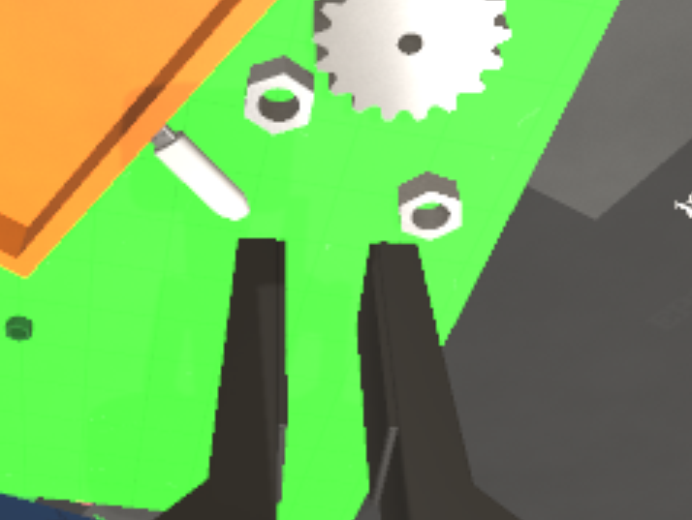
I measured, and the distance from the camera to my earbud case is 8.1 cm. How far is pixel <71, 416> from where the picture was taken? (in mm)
The distance from the camera to pixel <71, 416> is 373 millimeters.

